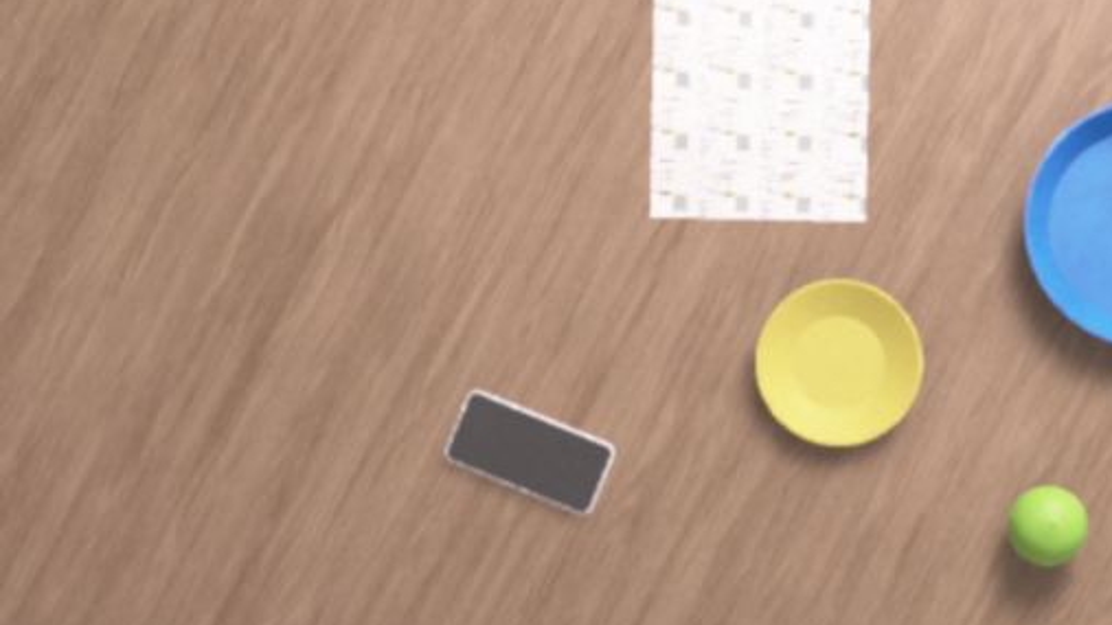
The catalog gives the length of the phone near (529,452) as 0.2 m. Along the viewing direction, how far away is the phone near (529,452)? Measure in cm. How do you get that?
Actual size = 20.0 cm (from the question)
Endpoints: (456, 422), (602, 482)
Size in pixels = √((602 − 456)² + (482 − 422)²) = 158 px
Focal length ≈ 3380 px
Depth = focal length × actual size ÷ size in pixels = 3380 × 20.0 ÷ 158 = 427.8 cm
